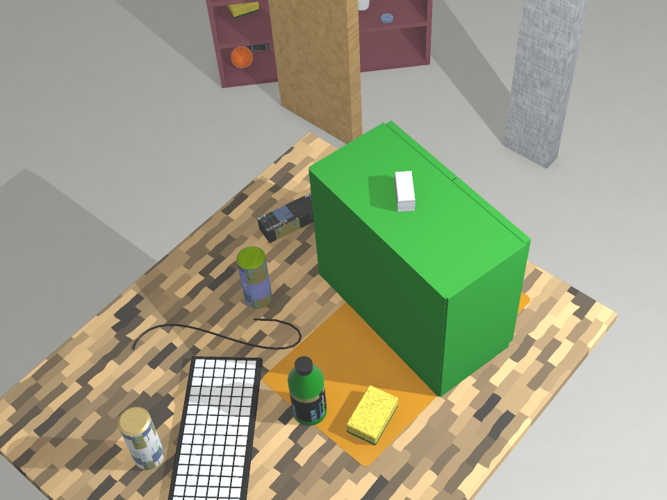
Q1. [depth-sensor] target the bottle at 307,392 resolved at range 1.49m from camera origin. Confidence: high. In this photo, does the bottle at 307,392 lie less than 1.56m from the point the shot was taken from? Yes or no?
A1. yes

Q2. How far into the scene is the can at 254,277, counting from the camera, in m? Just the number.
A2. 1.64

